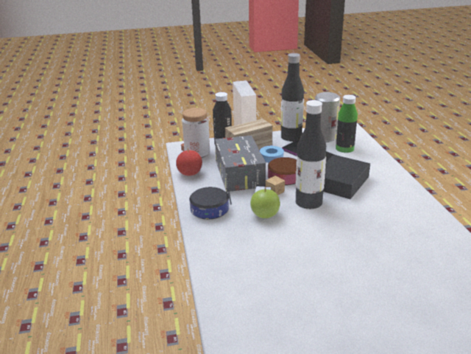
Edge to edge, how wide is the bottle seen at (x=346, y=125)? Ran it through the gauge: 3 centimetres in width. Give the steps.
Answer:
Physical span ≈ 3.0 cm (given)
There's nothing to calculate: the width is 3.0 cm.
